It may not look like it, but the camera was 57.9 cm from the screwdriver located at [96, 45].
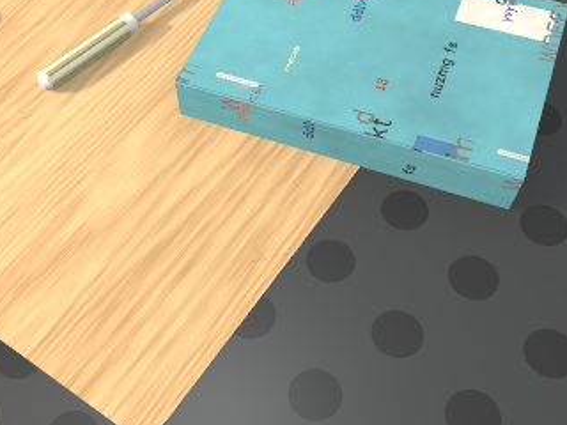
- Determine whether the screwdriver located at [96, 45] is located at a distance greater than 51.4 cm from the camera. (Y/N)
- Y
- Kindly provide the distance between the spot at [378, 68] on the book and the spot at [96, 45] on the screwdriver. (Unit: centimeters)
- about 22.3 cm
